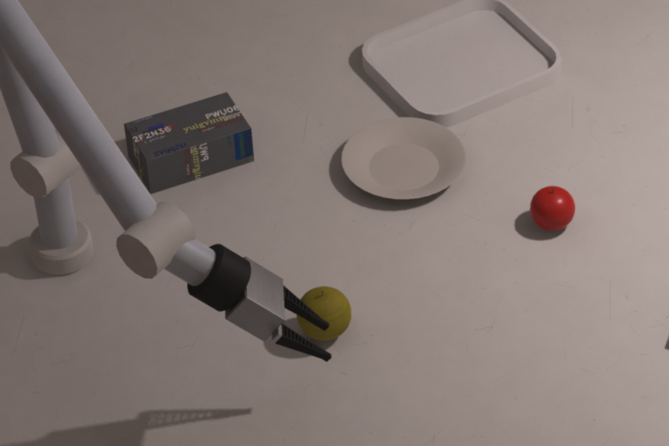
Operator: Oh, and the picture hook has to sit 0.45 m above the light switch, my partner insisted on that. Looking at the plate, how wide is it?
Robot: 0.18 m
